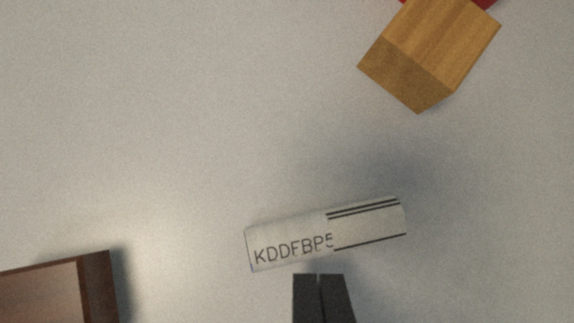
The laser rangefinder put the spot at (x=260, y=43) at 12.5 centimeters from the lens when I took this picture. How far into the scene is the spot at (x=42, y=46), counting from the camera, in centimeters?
Depth: 11.7 centimeters.
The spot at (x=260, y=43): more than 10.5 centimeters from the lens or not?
Yes
